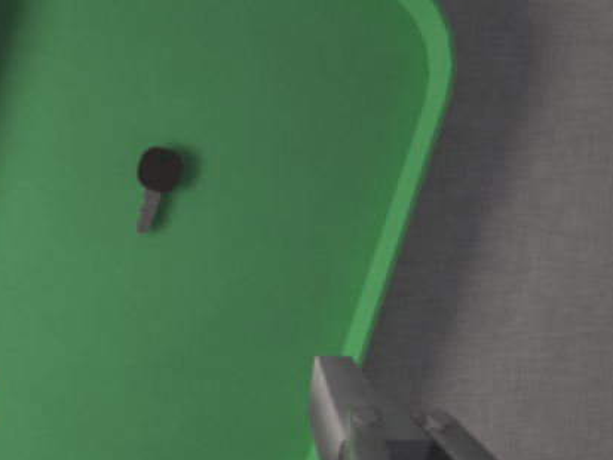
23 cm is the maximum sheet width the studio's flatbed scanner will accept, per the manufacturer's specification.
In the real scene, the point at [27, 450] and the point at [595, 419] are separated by 29.3 cm, point to point.
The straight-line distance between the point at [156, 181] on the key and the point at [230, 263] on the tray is 5.2 cm.
